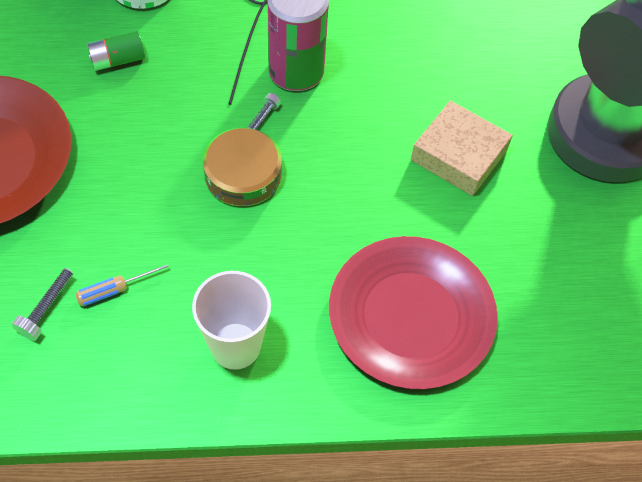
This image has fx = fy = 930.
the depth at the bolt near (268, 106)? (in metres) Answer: 1.054 m
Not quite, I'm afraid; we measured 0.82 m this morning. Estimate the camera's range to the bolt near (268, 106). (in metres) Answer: 0.82 m
